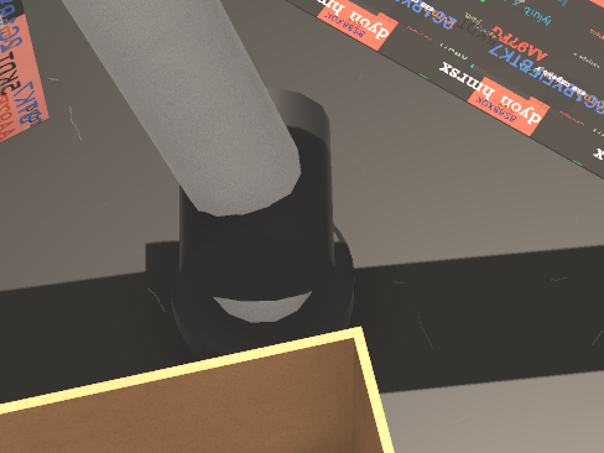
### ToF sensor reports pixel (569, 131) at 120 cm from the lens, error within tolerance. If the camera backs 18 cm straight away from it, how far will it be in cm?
138 cm.

